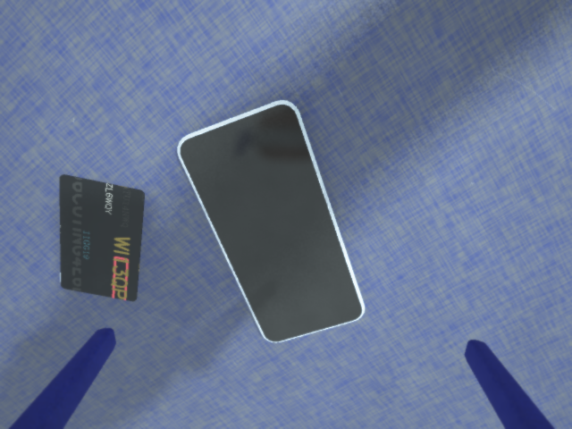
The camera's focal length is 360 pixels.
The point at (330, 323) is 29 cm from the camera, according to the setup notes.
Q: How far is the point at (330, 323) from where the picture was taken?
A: 29 cm.
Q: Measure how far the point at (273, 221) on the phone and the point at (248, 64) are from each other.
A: ~10.5 cm.
